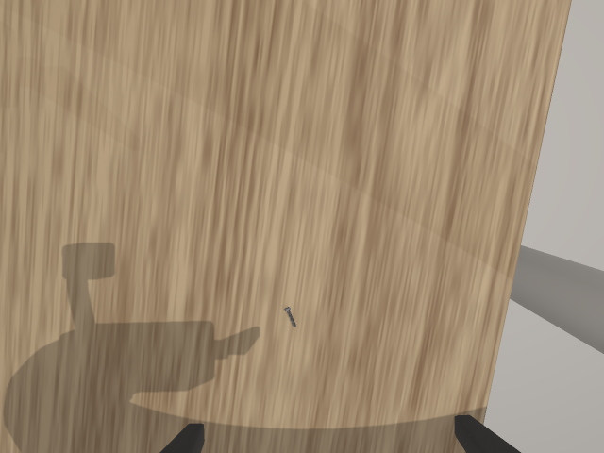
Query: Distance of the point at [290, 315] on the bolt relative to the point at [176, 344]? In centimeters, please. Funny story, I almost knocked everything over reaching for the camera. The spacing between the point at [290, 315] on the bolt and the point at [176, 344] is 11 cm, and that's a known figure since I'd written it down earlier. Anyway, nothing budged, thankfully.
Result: 11
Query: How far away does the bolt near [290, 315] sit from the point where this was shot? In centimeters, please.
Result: 35.5
